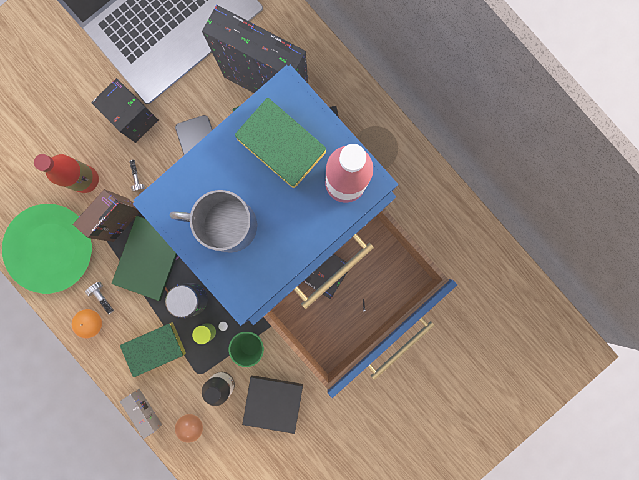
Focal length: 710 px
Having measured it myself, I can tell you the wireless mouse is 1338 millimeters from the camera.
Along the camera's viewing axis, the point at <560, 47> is 2197 millimeters out.
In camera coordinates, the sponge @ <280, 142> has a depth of 1012 millimeters.
